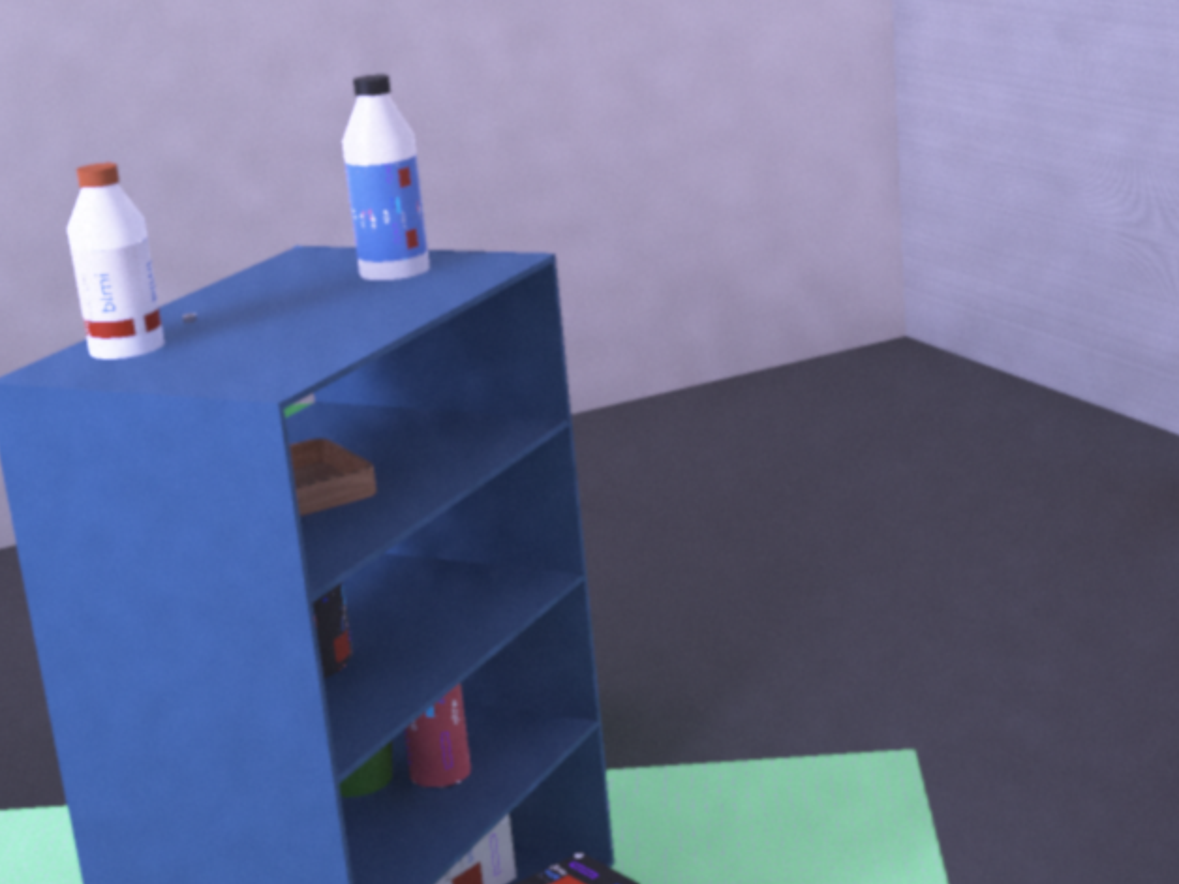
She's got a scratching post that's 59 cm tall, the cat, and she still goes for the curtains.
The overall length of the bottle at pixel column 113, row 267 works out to 15 cm.
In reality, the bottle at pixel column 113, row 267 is 5 cm wide.
